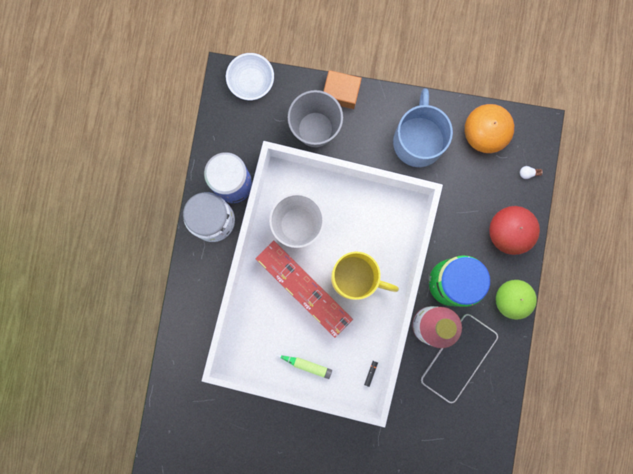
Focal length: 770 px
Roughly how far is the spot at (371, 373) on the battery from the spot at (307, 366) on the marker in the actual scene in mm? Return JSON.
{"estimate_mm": 107}

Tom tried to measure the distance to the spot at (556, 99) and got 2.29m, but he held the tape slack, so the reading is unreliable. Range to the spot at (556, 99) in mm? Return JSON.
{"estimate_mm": 2107}

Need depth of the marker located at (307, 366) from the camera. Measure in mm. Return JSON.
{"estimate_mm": 1284}

